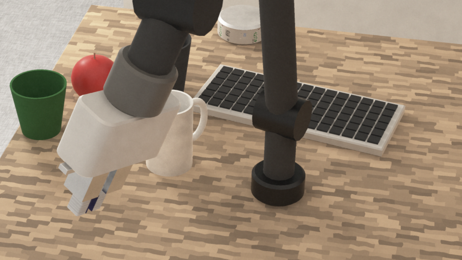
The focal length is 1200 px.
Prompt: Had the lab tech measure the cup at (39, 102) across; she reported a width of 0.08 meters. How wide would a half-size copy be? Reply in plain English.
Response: It works out to 0.04 meters.

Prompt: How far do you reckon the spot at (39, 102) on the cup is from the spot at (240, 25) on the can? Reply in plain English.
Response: The Euclidean distance from the spot at (39, 102) on the cup to the spot at (240, 25) on the can measures 0.47 meters.

